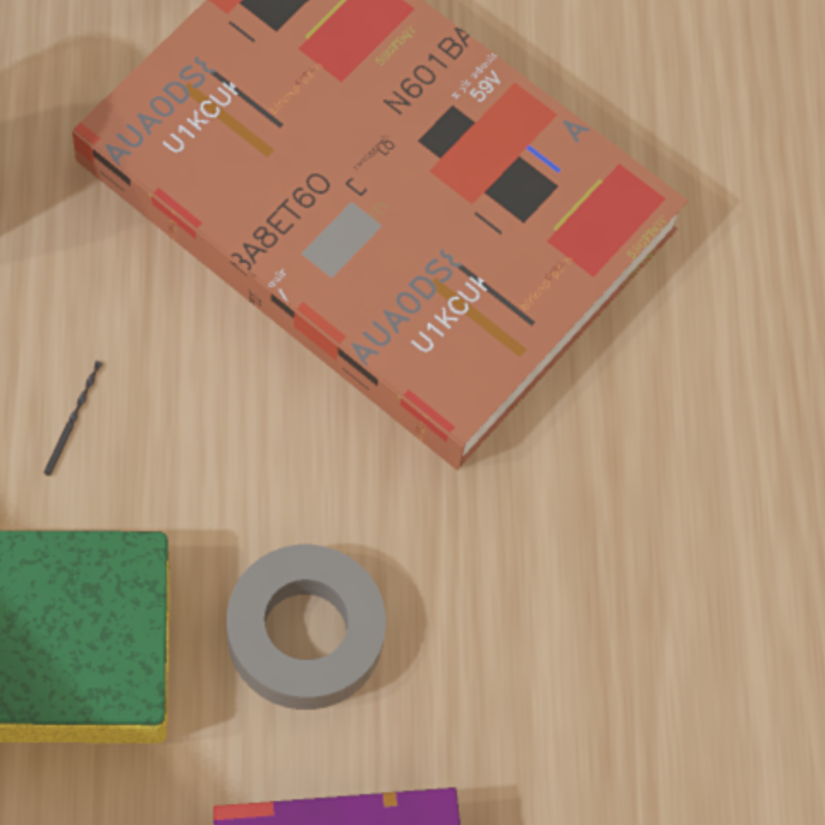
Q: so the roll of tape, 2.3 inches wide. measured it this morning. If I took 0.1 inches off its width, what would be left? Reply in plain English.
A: That comes to 2.2 inches.
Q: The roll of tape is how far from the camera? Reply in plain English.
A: The roll of tape is at a depth of 38.3 inches.
